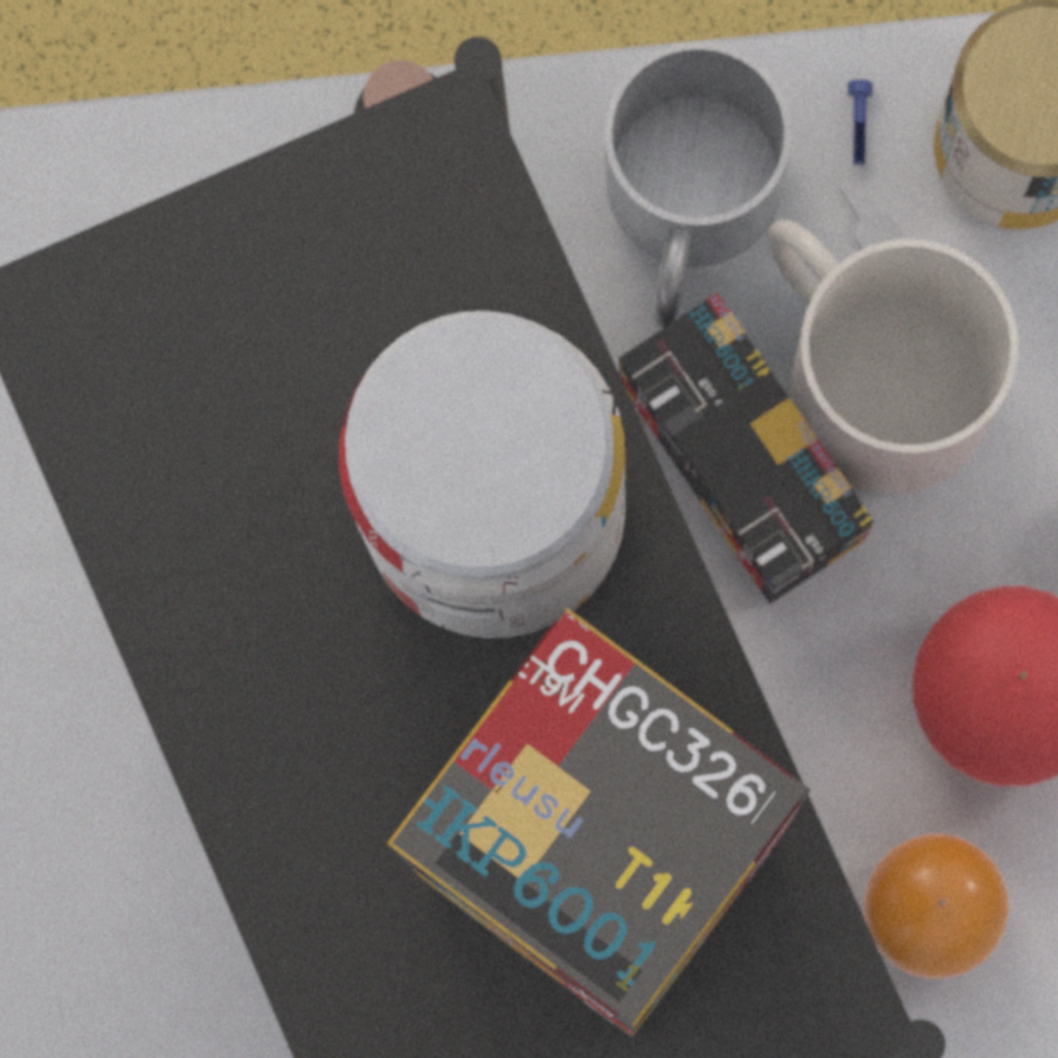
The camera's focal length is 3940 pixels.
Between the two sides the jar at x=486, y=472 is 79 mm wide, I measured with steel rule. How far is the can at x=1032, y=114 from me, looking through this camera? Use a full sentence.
The depth of the can at x=1032, y=114 is 1684 mm.
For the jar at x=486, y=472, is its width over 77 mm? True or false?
true
